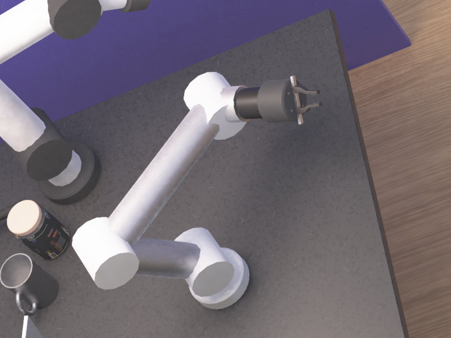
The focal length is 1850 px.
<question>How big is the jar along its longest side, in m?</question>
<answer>About 0.15 meters</answer>
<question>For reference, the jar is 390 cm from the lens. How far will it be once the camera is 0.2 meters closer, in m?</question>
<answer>3.7 meters</answer>
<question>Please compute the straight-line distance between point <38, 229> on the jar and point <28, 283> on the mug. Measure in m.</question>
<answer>About 0.12 meters</answer>
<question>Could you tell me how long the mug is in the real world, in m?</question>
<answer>About 0.13 meters</answer>
